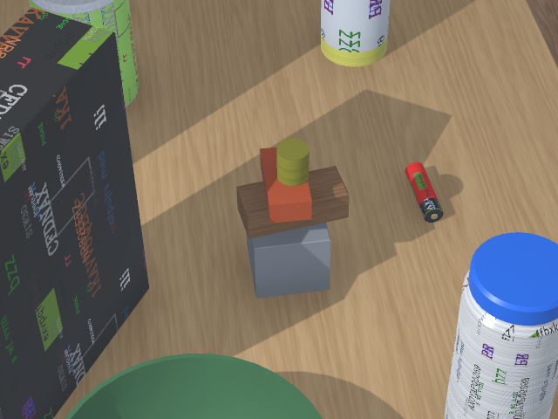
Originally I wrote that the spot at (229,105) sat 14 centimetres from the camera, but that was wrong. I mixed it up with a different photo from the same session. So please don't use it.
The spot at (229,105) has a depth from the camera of 99 centimetres.
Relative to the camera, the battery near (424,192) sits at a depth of 89 centimetres.
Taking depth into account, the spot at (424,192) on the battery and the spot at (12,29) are 33 centimetres apart.
